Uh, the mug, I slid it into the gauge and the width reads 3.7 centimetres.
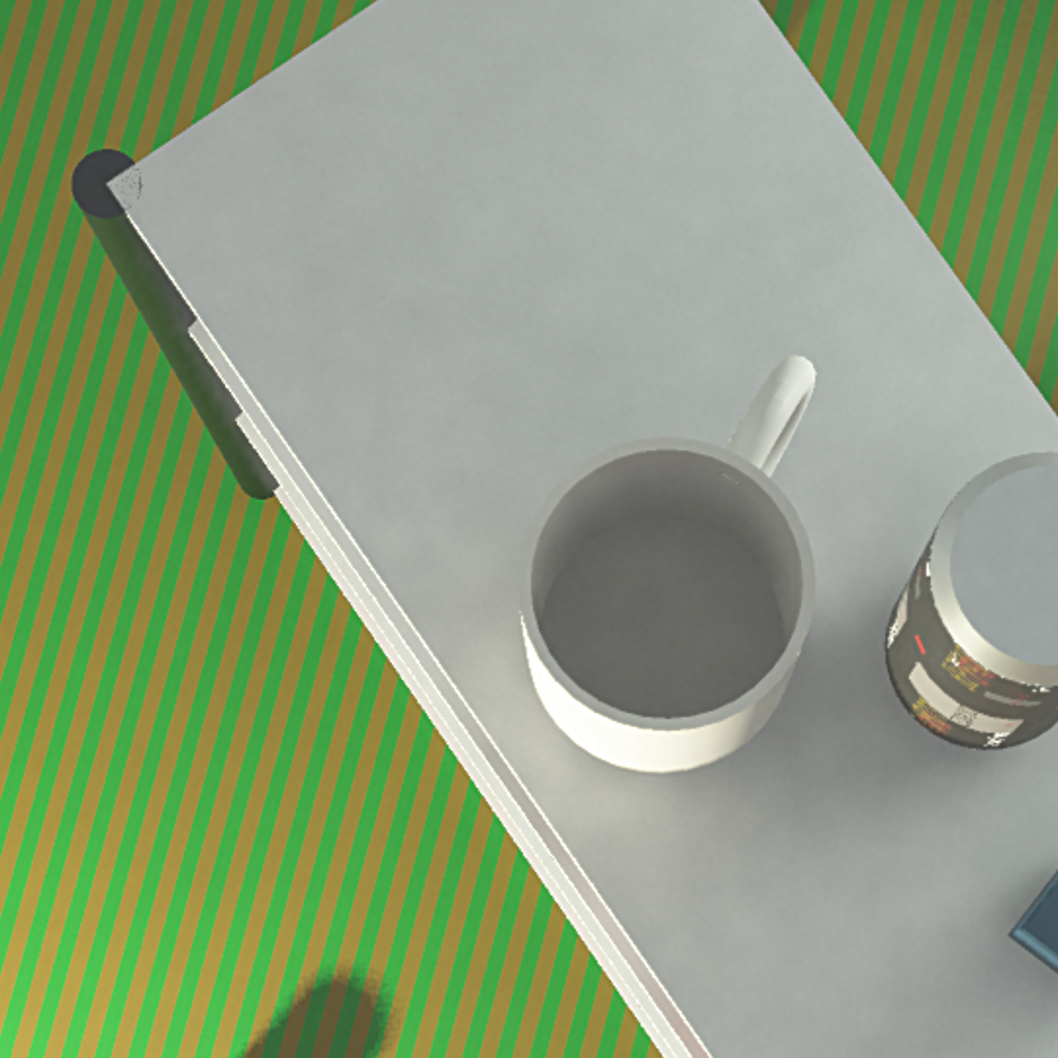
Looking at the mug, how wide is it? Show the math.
Actual size = 3.7 cm (your figure)
So the width is 3.7 cm.
